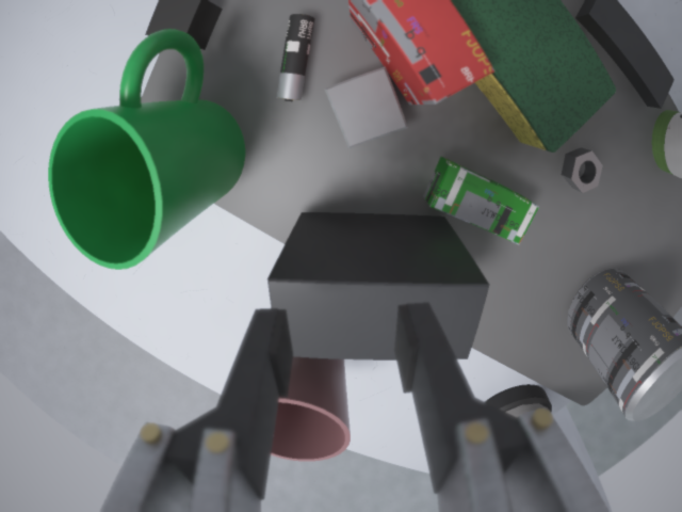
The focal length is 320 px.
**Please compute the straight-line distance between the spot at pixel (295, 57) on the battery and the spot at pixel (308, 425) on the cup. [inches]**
About 8.9 inches, straight-line.

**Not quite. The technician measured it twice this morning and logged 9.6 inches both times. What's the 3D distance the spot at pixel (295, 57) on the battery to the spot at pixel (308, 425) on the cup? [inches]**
It comes to 9.6 inches.

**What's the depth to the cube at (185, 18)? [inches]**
5.4 inches.

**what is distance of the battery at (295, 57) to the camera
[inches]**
The depth is 6.4 inches.

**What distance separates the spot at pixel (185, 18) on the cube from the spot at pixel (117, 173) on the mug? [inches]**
I get 4 inches.

